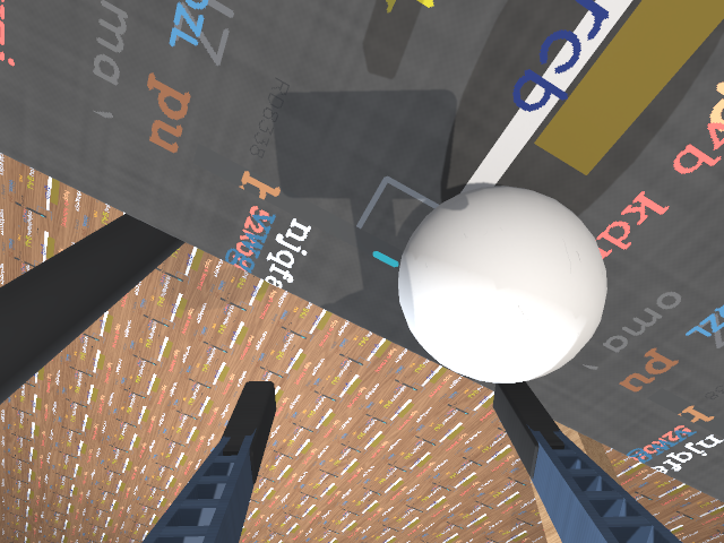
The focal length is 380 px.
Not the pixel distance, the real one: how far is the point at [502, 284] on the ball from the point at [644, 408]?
About 14 cm.
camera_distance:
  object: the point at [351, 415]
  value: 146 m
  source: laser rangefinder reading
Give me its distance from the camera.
About 146 cm, going by the photo. Is 146 m a typo?
